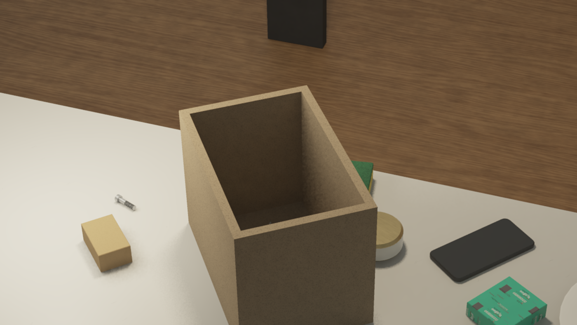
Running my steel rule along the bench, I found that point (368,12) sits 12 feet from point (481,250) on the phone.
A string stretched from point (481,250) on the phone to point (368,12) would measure 12 feet.
